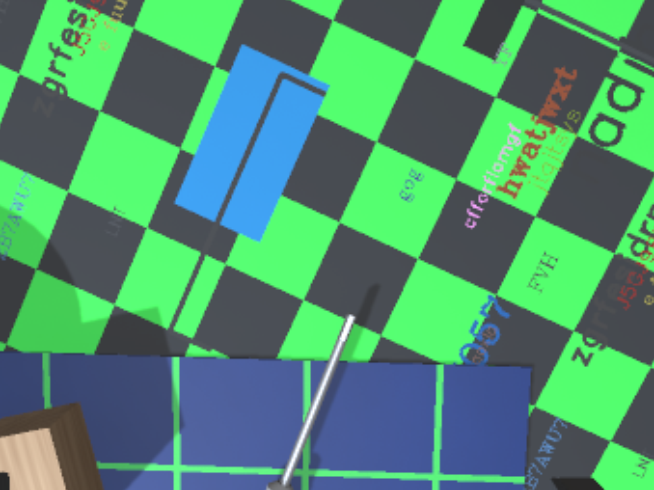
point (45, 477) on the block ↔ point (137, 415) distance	4.1 cm
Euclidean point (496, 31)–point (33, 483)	22.3 cm
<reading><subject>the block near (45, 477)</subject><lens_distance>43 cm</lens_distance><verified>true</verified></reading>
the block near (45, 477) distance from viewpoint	43 cm
